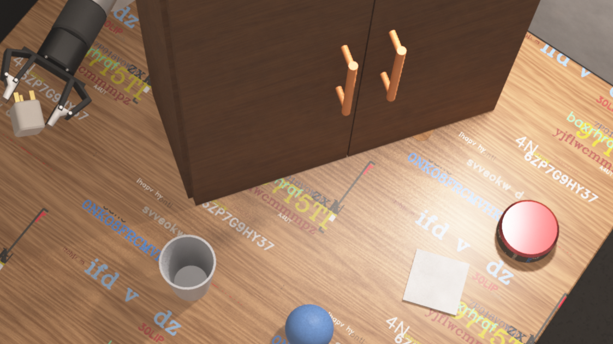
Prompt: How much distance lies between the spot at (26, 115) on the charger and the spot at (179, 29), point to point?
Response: Somewhere around 1.7 feet.

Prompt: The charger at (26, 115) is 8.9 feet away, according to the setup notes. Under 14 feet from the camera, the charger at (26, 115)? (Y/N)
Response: Y

